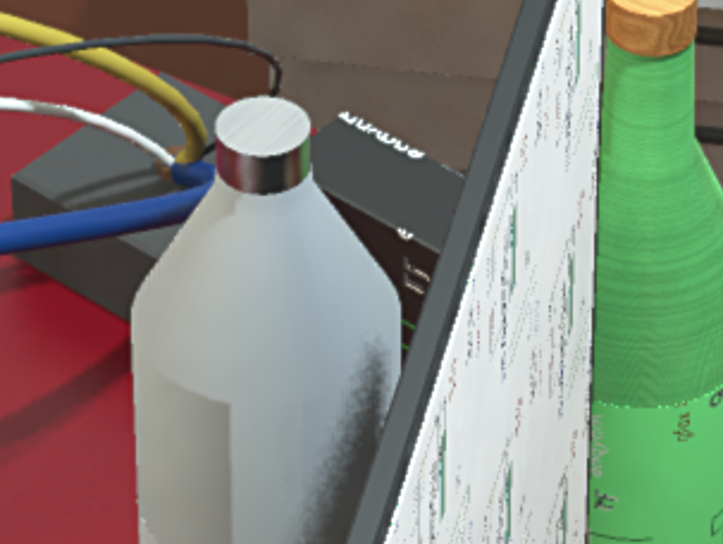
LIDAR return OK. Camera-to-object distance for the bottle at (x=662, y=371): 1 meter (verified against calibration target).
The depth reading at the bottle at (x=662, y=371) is 1 meter.
